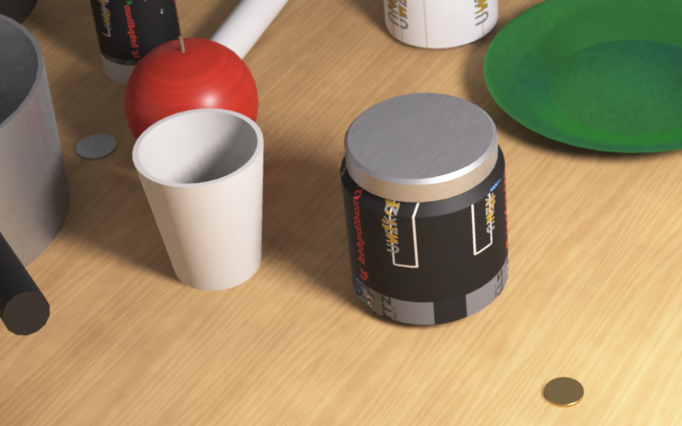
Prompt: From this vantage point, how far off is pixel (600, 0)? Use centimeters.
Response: 112.2

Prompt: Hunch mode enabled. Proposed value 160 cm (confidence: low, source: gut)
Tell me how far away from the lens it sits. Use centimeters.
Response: 112.2

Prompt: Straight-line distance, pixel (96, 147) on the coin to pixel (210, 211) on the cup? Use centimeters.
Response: 18.1

